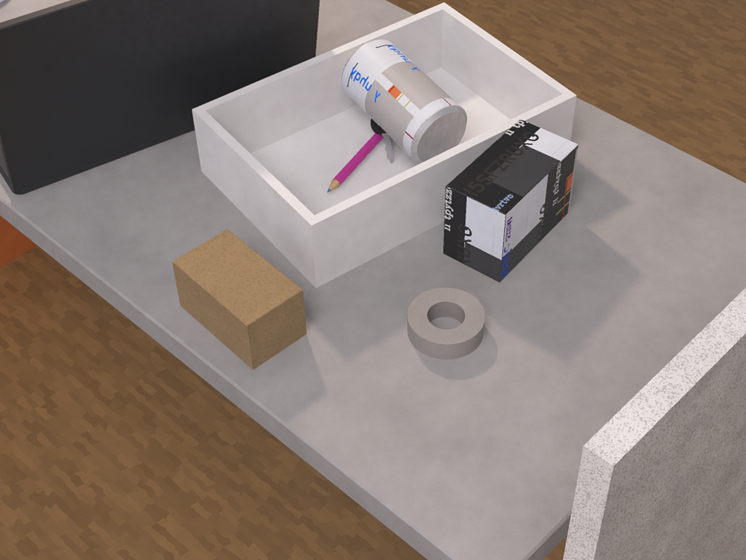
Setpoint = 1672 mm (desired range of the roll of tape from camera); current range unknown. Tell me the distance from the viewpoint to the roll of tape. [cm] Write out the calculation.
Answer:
Actual size: about 6.4 cm
Opposite edges: (407, 323), (484, 323)
Apparent size = 484 - 407 = 77 px
Focal length: about 1210 px
Depth = focal length * actual size / apparent size = 1210 * 6.4 / 77 = 100.6 cm
